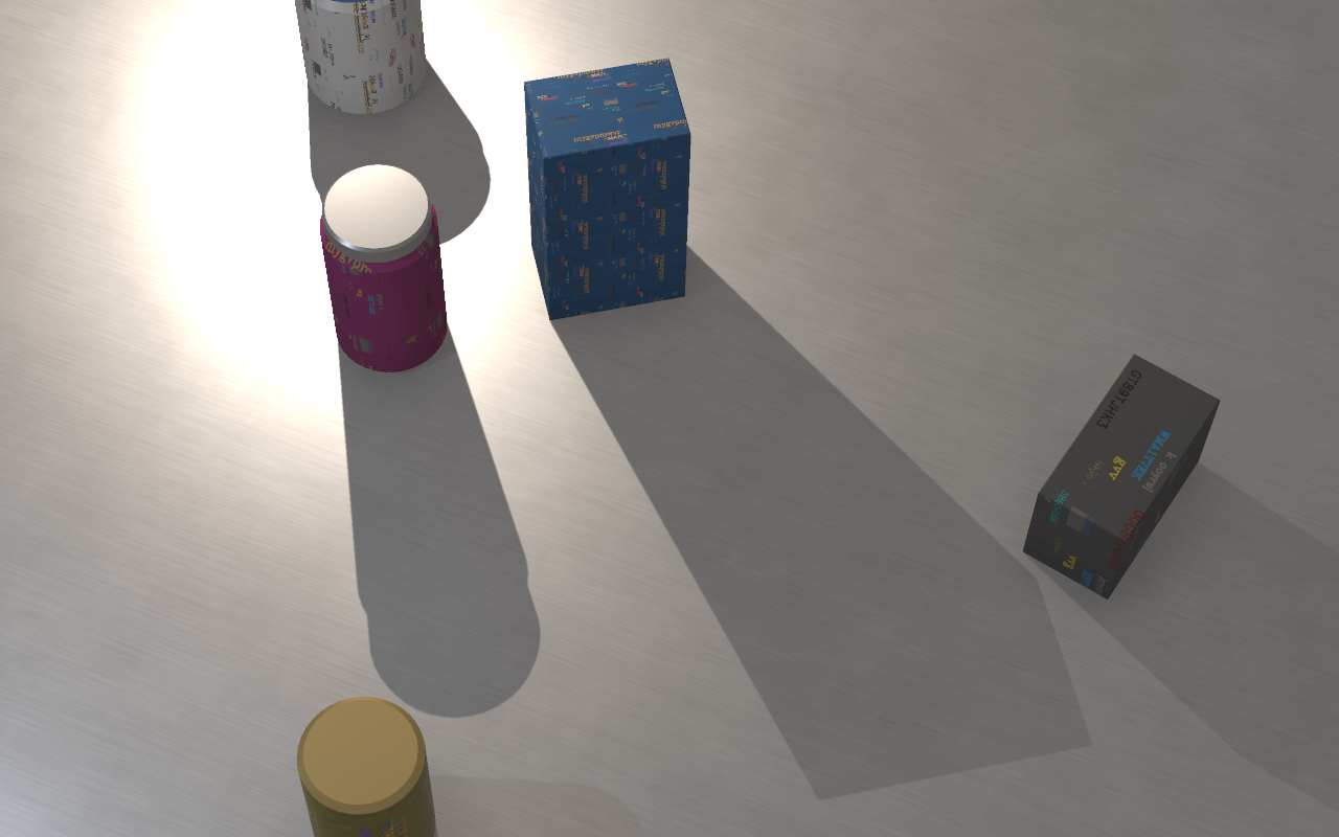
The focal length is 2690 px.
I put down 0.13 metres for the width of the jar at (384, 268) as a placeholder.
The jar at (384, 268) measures 0.07 metres across.
